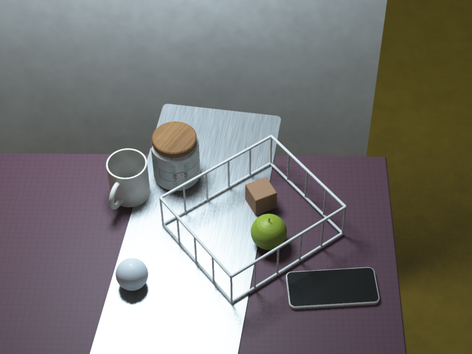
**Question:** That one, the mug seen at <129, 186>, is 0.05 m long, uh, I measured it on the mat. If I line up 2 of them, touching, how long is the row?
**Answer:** That would be 0.1 m.

